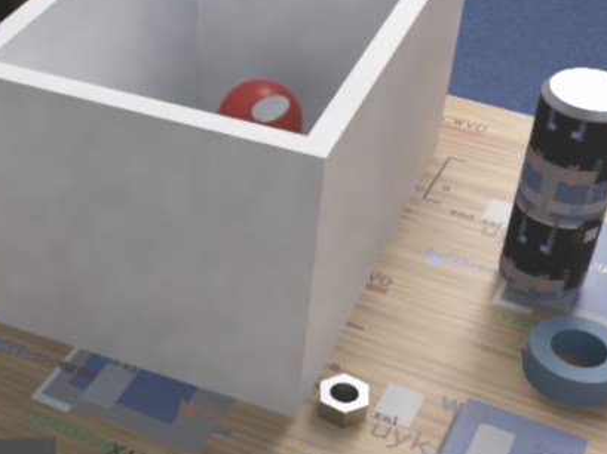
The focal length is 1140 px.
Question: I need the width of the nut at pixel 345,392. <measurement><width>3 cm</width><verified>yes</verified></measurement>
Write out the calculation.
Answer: Actual span = 3.0 cm (your figure)
No estimate is needed, so the answer is 3.0 cm.
